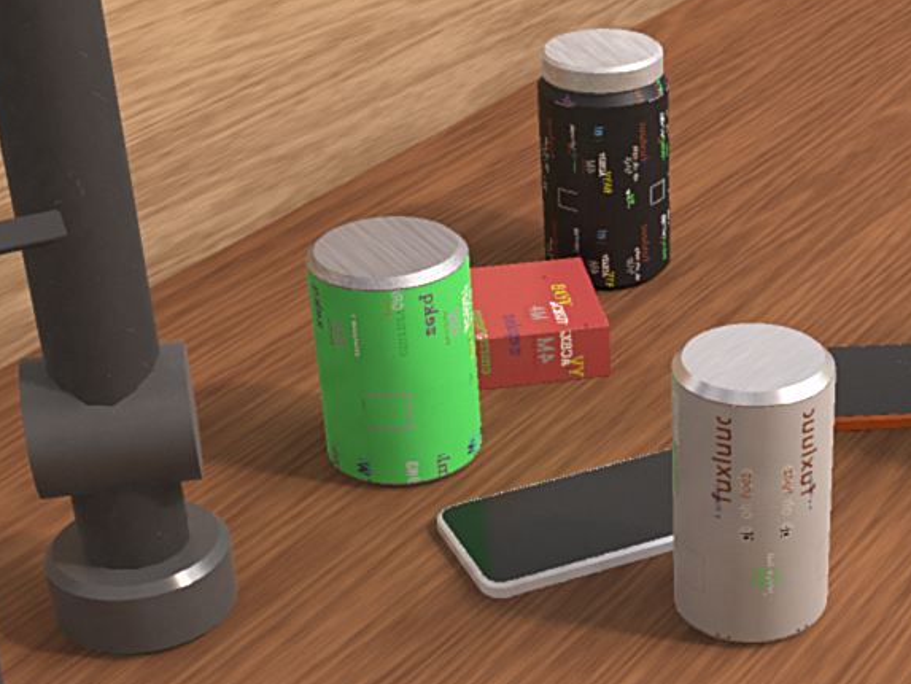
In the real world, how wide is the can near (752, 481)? 64 millimetres or so.
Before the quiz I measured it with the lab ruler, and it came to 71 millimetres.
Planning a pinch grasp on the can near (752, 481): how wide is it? That's given as 71 millimetres.
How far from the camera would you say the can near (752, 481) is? 873 millimetres from the camera.
